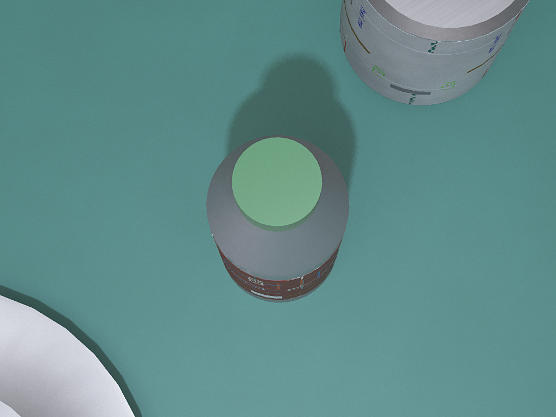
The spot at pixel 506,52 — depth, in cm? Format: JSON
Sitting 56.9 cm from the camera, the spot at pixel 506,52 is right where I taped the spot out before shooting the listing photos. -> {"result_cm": 56.9}
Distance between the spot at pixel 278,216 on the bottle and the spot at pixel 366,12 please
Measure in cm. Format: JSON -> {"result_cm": 10.9}
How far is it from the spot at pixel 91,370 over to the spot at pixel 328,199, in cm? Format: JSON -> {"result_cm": 15.2}
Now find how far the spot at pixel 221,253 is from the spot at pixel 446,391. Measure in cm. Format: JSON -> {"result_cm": 12.8}
